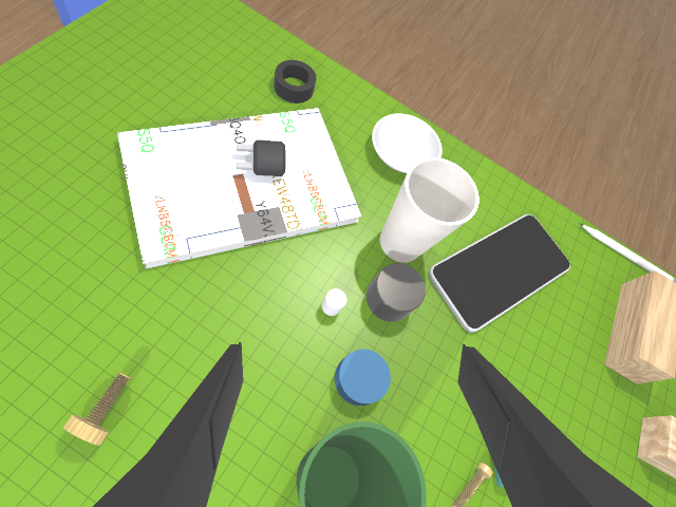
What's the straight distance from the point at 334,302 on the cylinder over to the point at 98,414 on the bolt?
20 centimeters
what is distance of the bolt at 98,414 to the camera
31.2 centimeters
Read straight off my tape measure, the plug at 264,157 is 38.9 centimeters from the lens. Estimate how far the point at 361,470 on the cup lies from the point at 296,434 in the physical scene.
5.7 centimeters
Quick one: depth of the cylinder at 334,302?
36.1 centimeters
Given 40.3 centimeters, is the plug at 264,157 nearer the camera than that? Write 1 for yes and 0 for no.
1
